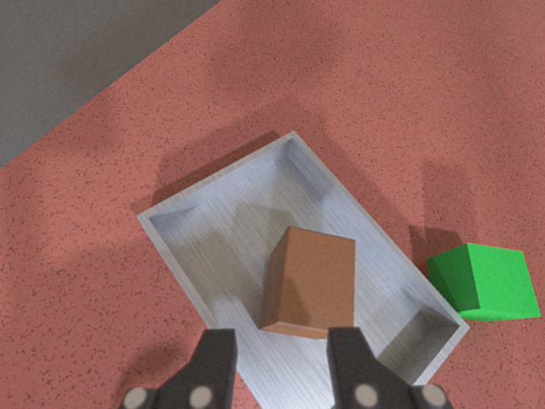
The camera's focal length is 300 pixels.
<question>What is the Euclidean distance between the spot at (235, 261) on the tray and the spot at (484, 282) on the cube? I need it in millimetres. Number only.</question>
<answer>141</answer>
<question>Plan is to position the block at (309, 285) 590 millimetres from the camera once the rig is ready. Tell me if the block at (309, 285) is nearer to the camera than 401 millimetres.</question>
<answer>yes</answer>
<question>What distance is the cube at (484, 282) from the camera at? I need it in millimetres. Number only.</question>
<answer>167</answer>
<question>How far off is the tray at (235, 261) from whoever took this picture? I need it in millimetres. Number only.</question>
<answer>181</answer>
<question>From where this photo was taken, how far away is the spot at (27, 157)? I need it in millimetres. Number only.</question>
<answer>188</answer>
